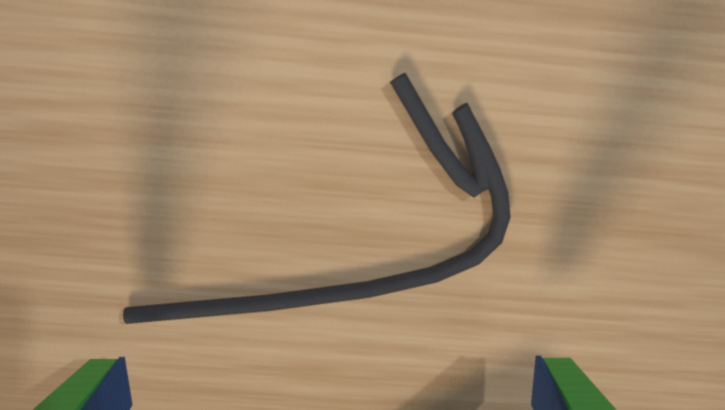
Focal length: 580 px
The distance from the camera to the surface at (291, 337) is 158 mm.
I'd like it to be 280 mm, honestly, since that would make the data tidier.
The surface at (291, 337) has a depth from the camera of 158 mm.
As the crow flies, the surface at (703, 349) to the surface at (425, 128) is 103 mm.
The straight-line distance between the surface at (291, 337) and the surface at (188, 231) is 40 mm.
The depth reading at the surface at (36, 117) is 140 mm.
